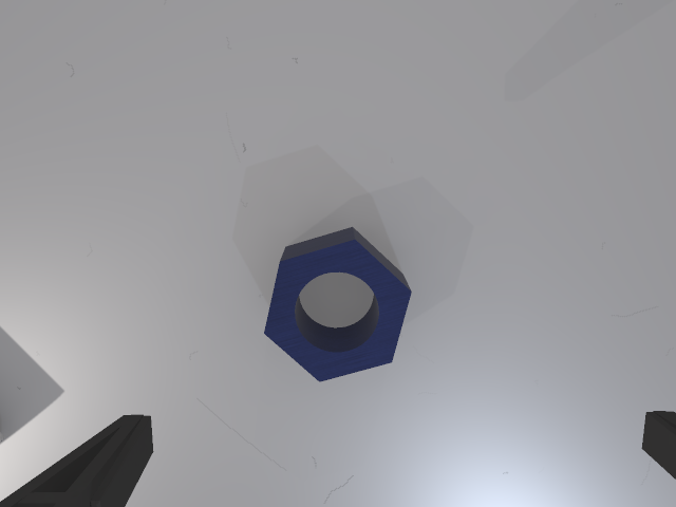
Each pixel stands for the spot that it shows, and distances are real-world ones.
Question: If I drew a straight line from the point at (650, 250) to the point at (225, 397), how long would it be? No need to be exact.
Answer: 0.14 m

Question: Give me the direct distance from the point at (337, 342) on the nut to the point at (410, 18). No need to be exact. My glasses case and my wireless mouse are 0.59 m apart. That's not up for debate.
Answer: 0.1 m

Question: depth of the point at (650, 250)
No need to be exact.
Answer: 0.18 m

